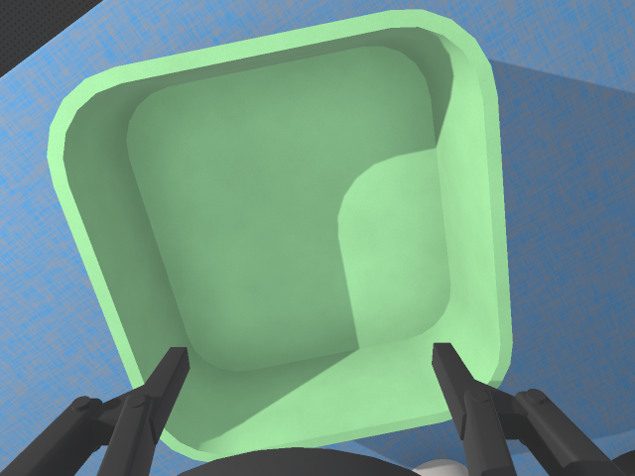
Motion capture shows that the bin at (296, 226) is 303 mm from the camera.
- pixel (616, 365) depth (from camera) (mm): 357
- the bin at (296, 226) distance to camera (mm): 303
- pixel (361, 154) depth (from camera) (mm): 290
